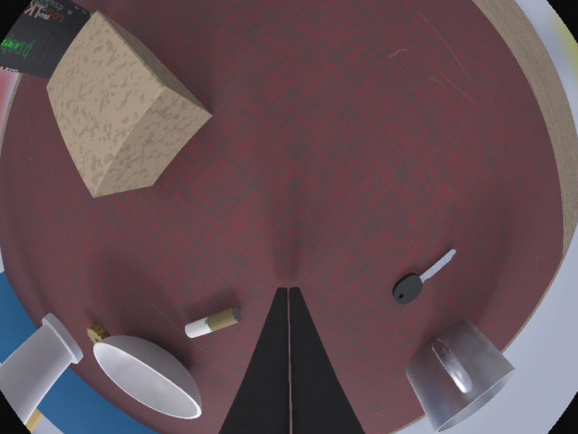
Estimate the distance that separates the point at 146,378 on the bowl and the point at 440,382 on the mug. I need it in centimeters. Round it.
27
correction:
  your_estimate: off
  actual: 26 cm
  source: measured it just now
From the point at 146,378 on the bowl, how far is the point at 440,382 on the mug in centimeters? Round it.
26
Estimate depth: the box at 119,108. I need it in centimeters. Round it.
5
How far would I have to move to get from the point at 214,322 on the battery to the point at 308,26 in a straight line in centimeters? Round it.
18
